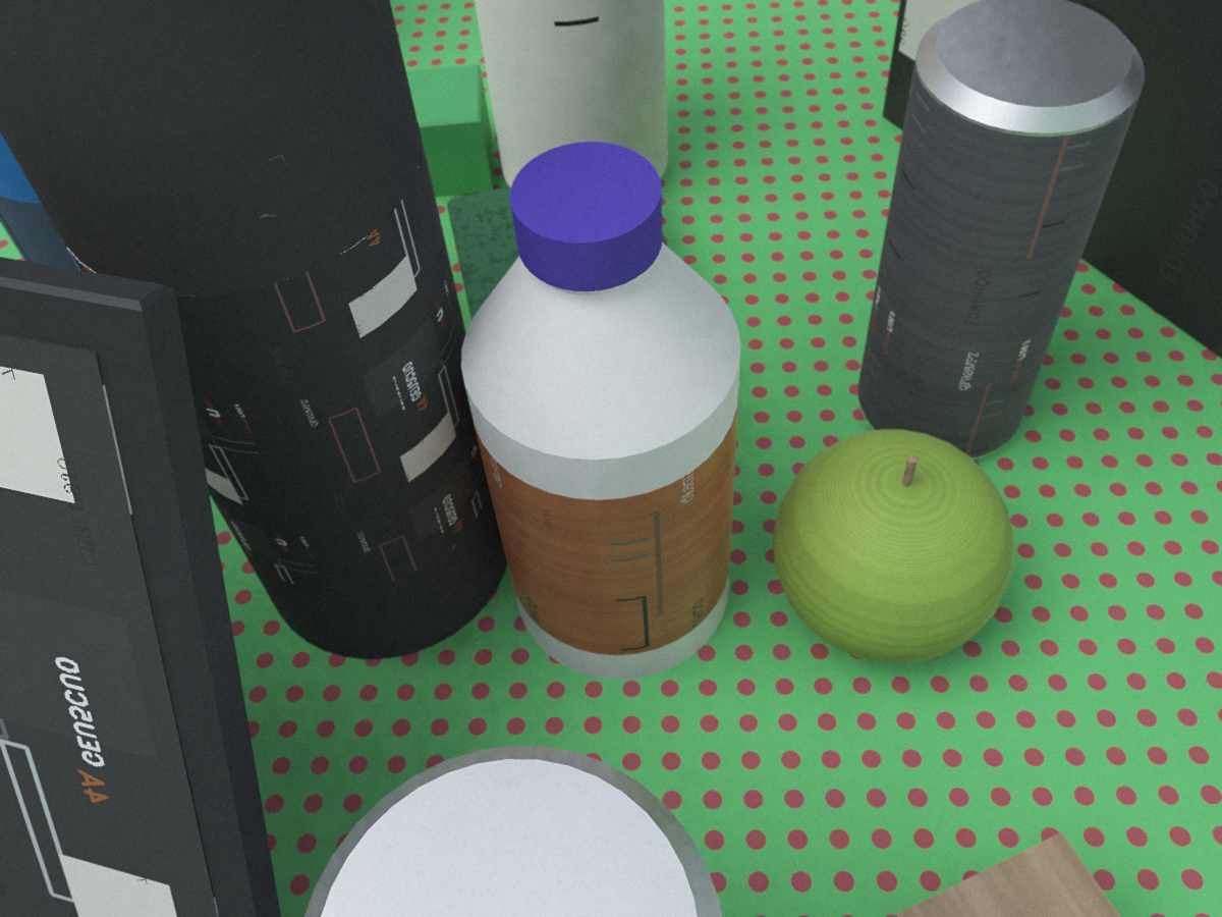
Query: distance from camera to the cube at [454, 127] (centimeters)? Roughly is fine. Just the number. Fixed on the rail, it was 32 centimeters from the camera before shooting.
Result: 32
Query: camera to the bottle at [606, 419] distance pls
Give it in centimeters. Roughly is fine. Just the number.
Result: 18
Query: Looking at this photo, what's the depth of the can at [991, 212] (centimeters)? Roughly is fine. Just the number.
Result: 21
